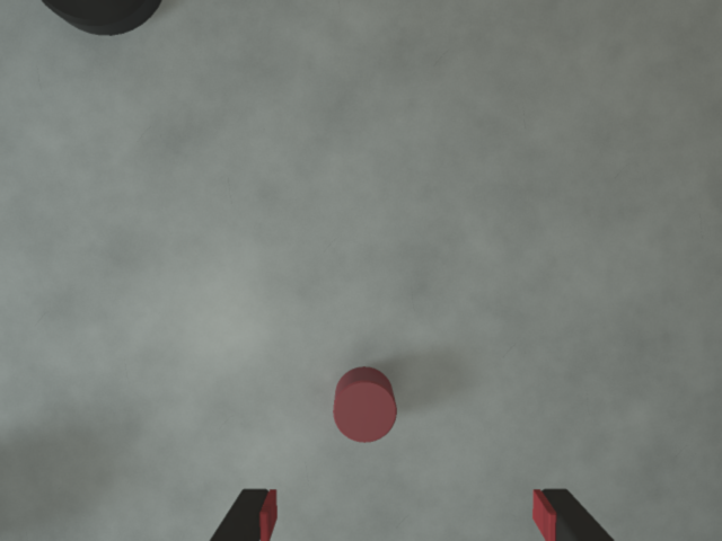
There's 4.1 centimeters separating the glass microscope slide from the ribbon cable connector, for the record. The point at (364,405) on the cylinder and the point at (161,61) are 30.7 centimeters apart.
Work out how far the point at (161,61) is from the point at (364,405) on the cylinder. 30.7 centimeters.
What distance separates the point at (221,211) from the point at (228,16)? 15 centimeters.
